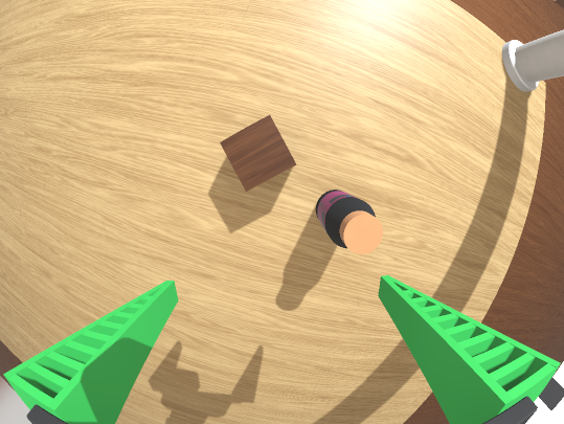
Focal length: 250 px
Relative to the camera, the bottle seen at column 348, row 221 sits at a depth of 0.167 m.
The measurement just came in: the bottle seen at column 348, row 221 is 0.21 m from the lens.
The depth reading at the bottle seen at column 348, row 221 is 0.21 m.
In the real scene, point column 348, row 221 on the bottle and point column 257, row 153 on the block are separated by 0.124 m, point to point.
